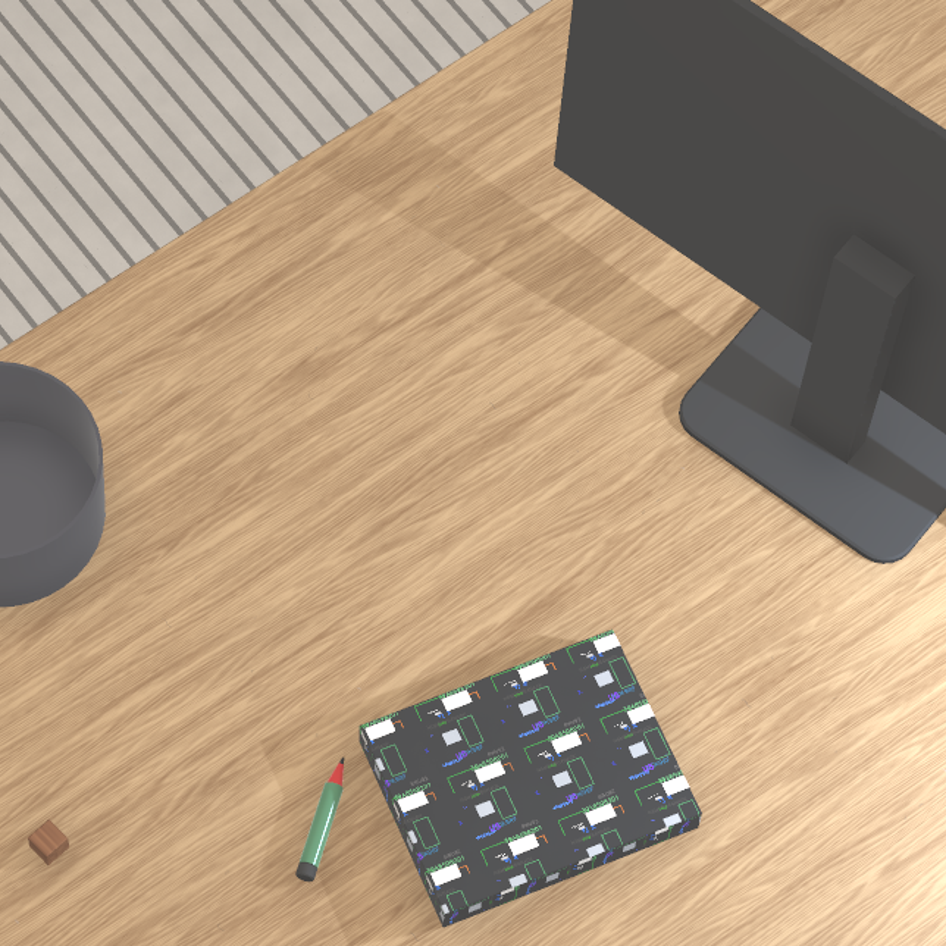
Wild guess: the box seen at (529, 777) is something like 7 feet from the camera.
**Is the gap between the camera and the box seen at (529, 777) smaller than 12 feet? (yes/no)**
Yes.

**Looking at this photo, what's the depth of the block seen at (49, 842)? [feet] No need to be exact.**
~9 feet.

